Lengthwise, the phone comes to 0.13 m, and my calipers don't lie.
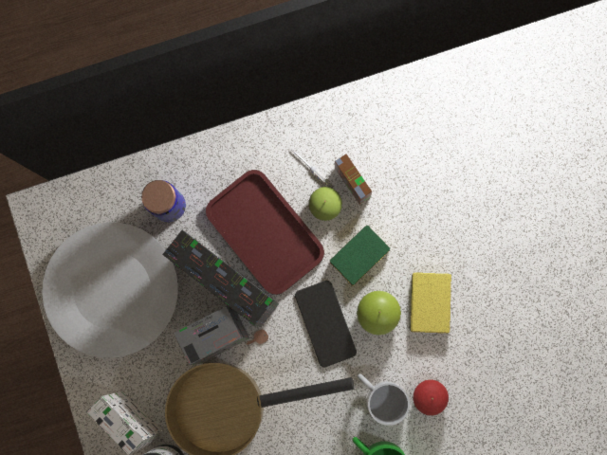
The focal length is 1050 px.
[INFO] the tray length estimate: 0.19 m.
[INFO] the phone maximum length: 0.13 m.
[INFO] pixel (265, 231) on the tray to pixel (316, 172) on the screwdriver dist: 0.13 m.
